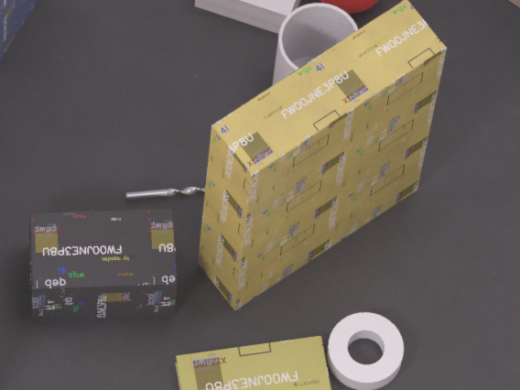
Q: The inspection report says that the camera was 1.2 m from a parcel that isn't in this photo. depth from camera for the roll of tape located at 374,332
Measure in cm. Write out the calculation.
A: Real span ≈ 6.3 cm
Edge pixels: (329, 344), (401, 358)
Span in pixels = √((401 − 329)² + (358 − 344)²) = 73 px
Focal length ≈ 4740 px
Depth = focal length × real span ÷ span in pixels = 4740 × 6.3 ÷ 73 = 409.1 cm
